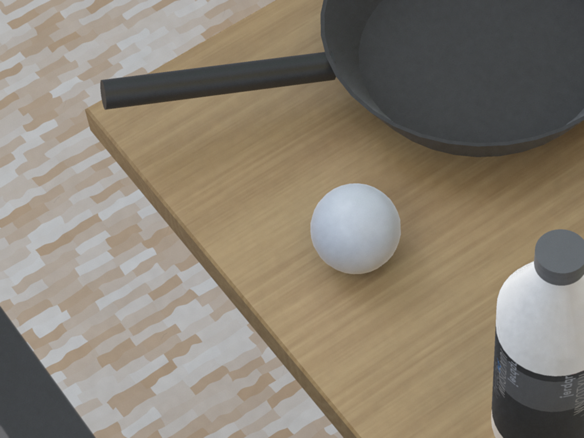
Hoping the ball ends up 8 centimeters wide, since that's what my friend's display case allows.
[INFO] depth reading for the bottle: 103 centimeters
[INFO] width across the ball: 6 centimeters
